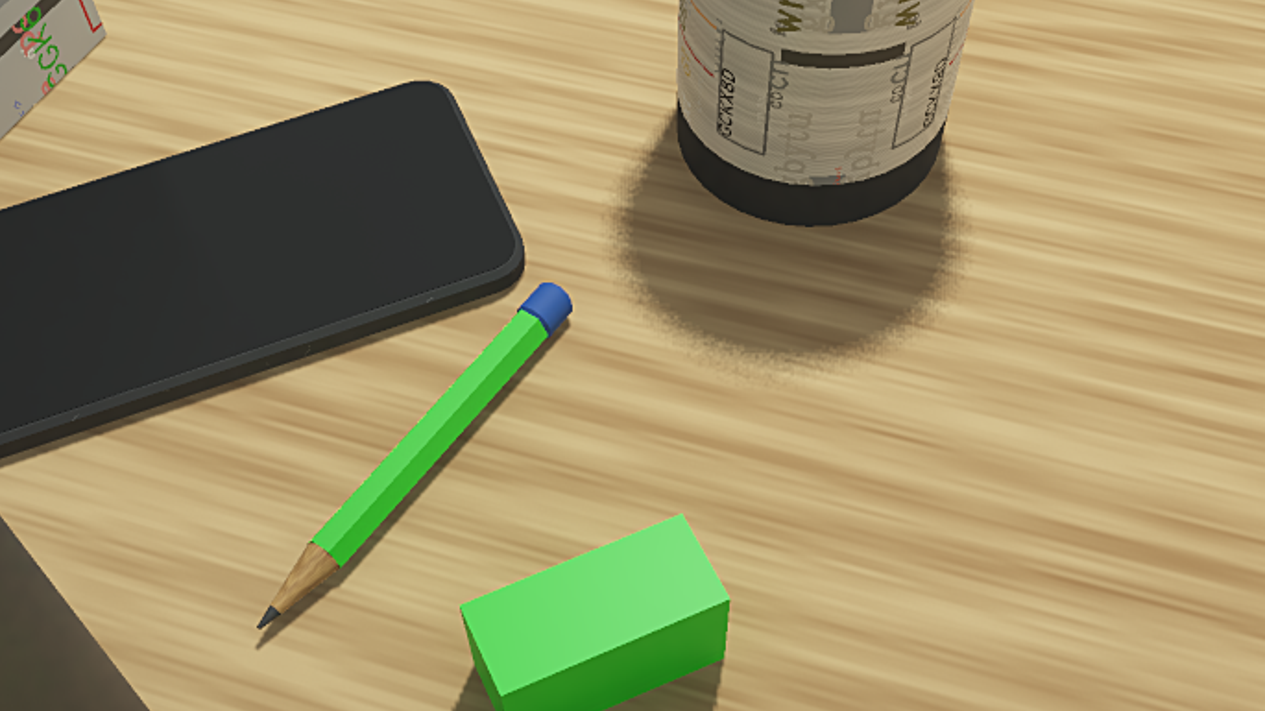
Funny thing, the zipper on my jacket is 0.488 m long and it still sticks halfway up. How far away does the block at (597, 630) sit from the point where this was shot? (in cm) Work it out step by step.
Actual size ≈ 5.1 cm
Edge pixels: (481, 679), (717, 578)
Size in the image = √((717 - 481)² + (679 - 578)²) = 257 px
Focal length ≈ 1480 px
Distance = focal length · actual size / size in the image = 1480 · 5.1 / 257 = 29.4 cm
